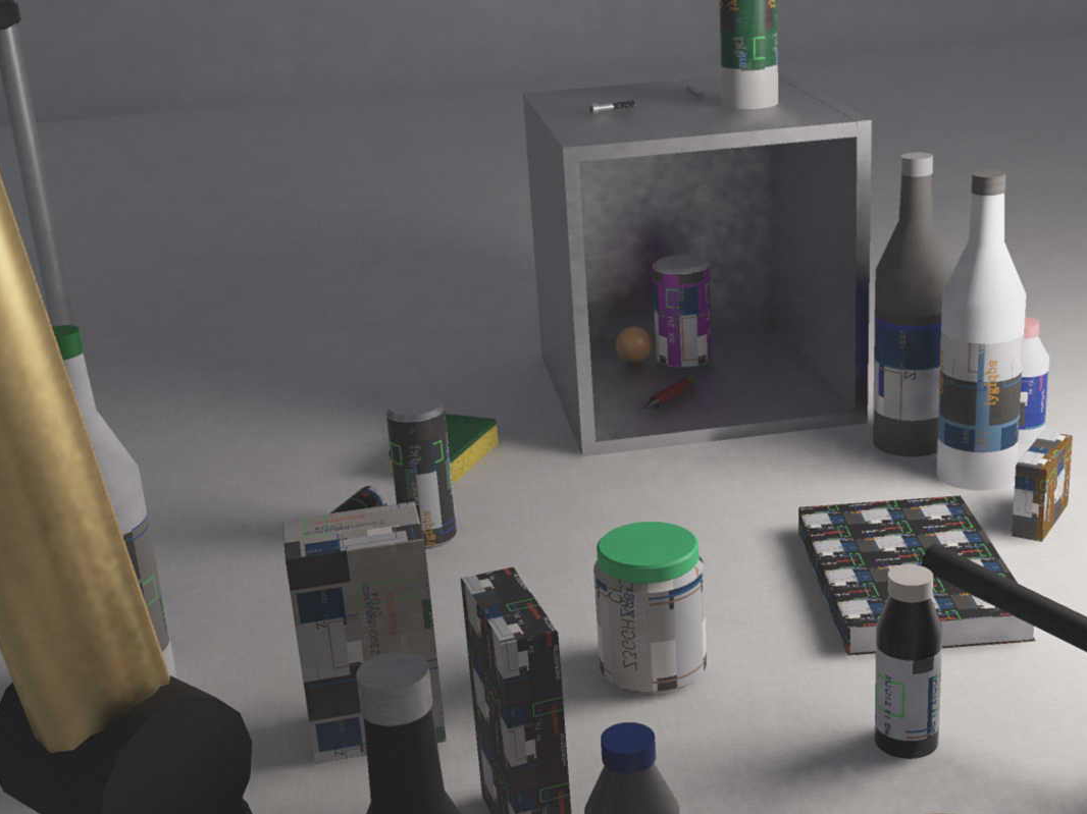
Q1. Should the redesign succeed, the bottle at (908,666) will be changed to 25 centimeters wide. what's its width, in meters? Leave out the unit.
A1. 0.043

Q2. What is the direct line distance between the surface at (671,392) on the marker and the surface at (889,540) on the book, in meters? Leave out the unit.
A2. 0.416

